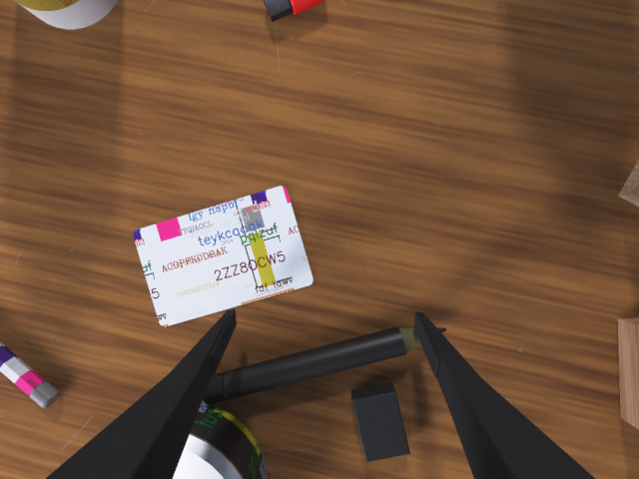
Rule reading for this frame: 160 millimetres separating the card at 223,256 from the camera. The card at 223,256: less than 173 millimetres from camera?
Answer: yes
